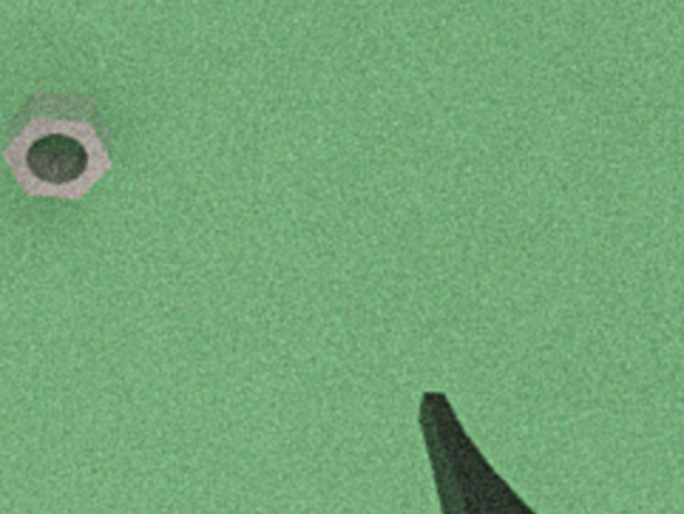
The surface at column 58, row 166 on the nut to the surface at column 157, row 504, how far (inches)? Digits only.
4
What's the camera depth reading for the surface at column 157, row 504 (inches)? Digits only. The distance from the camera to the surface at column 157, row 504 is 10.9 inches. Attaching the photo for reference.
10.9
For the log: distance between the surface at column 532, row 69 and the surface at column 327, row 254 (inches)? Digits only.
2
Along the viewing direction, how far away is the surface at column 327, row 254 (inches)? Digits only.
9.2
